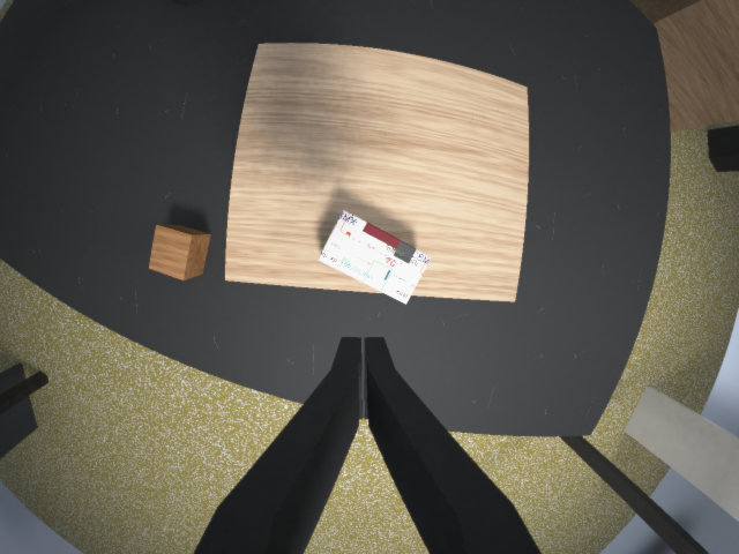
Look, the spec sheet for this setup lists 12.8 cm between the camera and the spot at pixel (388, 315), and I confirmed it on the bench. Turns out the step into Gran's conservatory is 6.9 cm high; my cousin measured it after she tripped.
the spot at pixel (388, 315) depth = 12.8 cm
